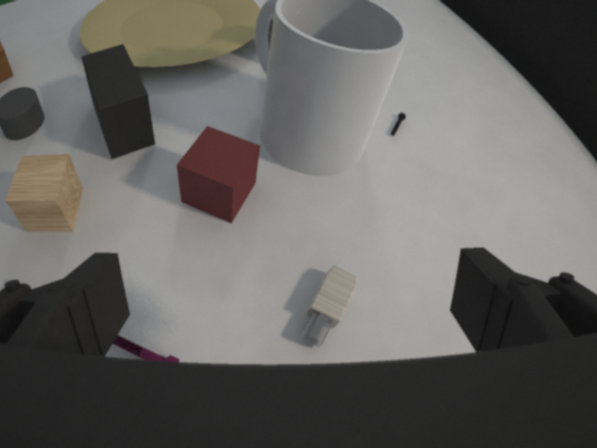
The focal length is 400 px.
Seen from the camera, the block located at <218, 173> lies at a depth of 22.1 centimetres.
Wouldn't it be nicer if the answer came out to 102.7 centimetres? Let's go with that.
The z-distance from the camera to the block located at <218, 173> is 22.1 centimetres.
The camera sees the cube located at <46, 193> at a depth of 19.7 centimetres.
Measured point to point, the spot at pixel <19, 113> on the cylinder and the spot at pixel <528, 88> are 52.1 centimetres apart.
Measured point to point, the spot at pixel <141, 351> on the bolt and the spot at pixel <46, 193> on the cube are 10.4 centimetres apart.
